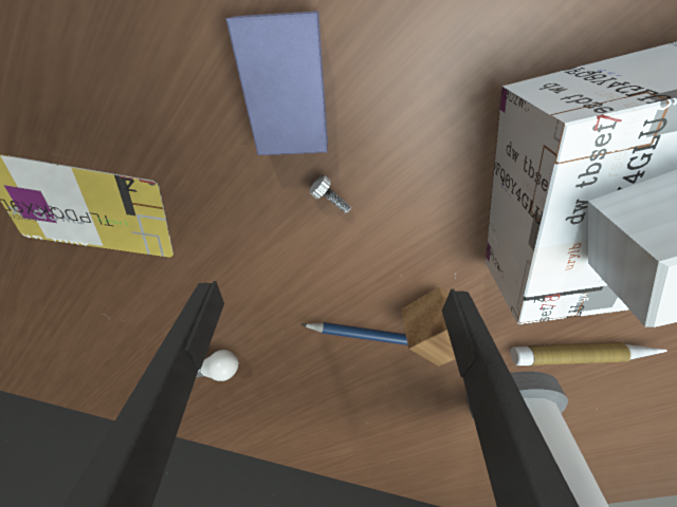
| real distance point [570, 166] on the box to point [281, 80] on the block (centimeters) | 10.5 |
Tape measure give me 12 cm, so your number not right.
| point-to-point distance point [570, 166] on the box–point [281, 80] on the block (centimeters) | 12 |
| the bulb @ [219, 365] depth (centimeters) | 28 |
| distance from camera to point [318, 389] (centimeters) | 35.8 |
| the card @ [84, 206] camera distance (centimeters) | 19.1 |
